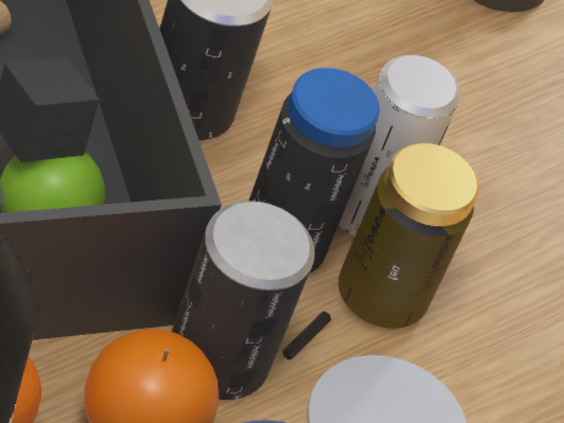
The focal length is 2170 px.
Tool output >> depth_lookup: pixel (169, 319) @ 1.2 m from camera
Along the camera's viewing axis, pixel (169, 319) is 1.2 m out.
